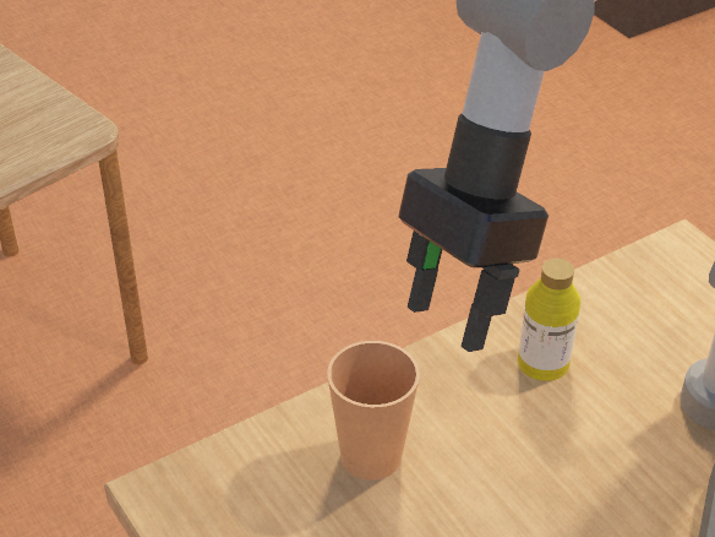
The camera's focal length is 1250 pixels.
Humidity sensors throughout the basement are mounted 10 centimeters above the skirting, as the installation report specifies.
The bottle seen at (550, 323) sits 116.9 centimeters from the camera.
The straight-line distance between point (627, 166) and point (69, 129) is 120.2 centimeters.
